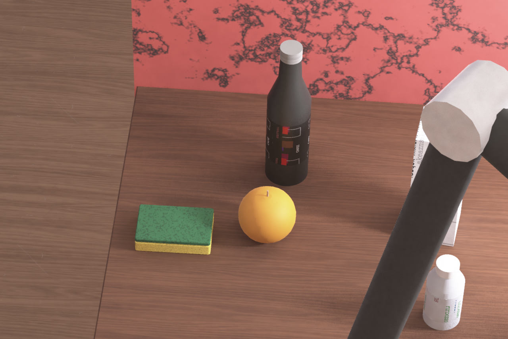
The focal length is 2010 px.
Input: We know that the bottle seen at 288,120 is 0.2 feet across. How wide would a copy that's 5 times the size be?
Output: It works out to 1 foot.
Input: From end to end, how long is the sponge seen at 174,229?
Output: The span of the sponge seen at 174,229 along its longest direction is 0.3 feet.
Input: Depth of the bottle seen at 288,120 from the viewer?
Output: Relative to the camera, the bottle seen at 288,120 sits at a depth of 9.1 feet.
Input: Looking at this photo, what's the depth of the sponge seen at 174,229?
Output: The z-distance from the camera to the sponge seen at 174,229 is 9.1 feet.
